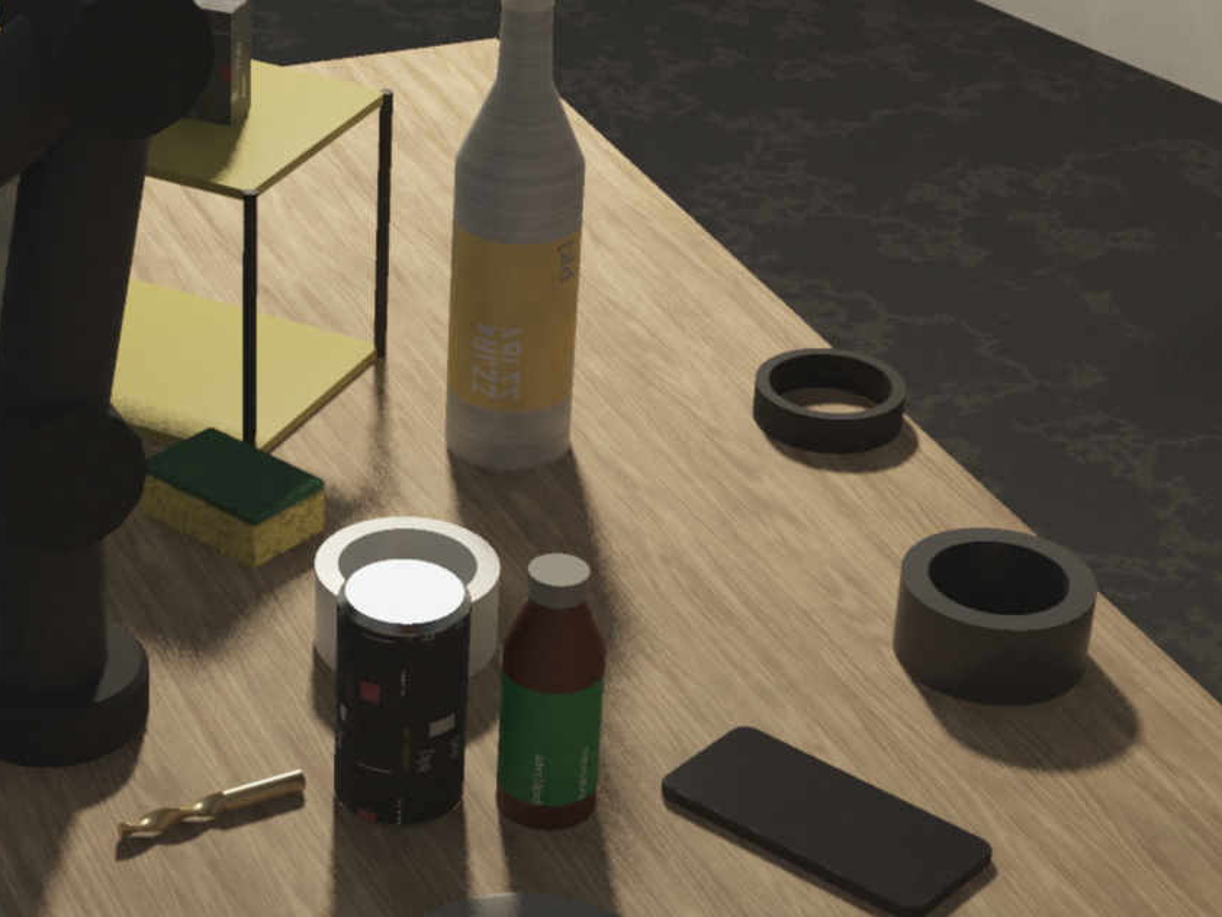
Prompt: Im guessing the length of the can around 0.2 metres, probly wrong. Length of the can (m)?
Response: ~0.13 metres

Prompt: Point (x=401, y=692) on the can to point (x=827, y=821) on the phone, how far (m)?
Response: ~0.23 metres

